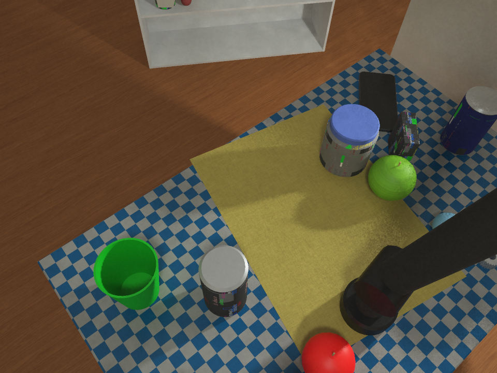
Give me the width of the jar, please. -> about 84 mm
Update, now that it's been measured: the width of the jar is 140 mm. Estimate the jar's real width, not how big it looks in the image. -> 140 mm
